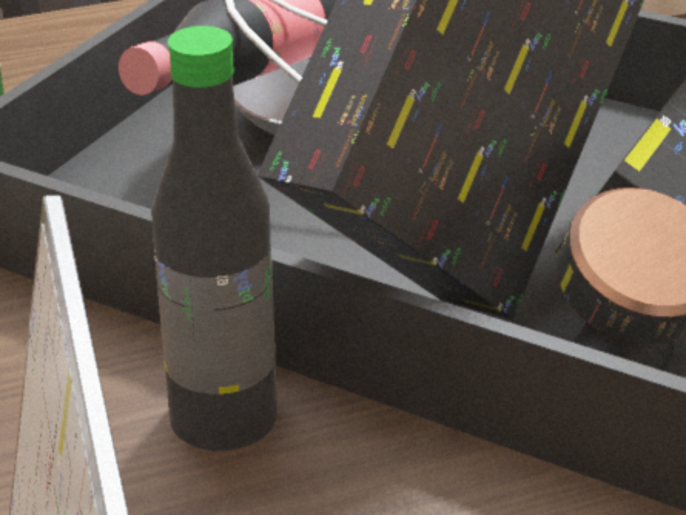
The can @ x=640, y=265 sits 0.797 meters from the camera.
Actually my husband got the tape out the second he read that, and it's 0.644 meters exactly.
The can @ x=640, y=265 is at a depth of 0.644 meters.
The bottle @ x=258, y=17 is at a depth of 0.811 meters.
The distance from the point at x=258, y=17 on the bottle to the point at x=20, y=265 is 0.185 meters.
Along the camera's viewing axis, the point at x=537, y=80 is 0.695 meters out.
